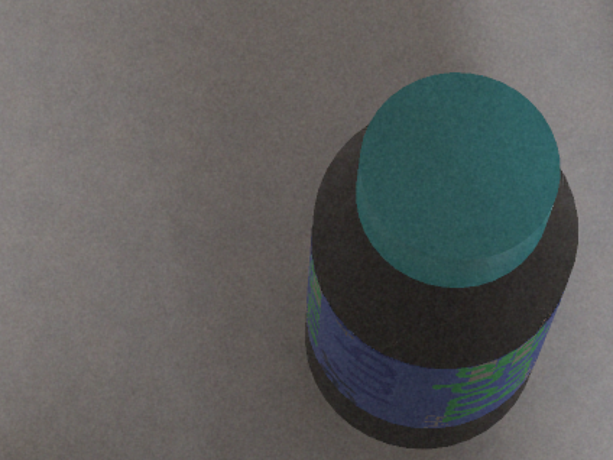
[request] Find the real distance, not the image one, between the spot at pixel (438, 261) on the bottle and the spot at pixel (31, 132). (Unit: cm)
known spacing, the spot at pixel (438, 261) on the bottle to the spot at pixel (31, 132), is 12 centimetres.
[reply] 12 centimetres
